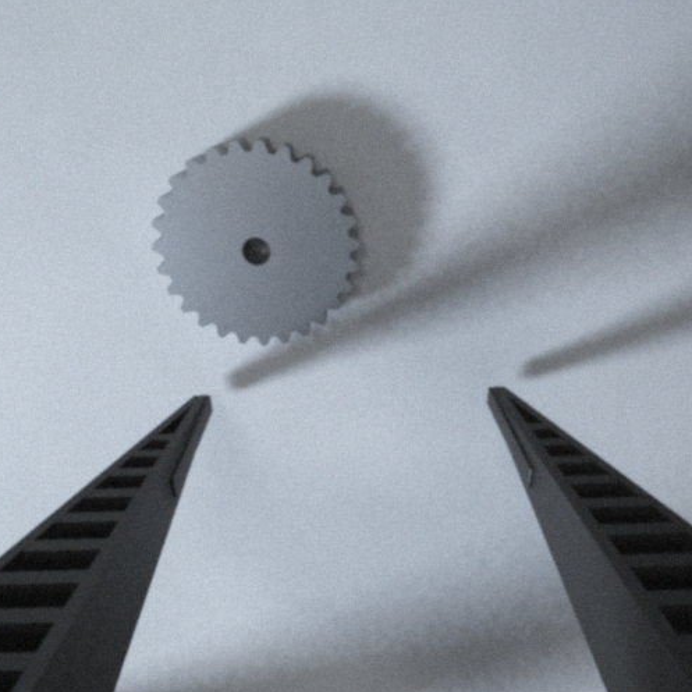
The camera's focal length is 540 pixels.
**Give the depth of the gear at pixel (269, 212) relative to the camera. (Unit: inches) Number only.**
5.3

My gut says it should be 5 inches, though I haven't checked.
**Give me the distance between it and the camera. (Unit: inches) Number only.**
5.3

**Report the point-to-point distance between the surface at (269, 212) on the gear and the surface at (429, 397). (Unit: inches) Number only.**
3

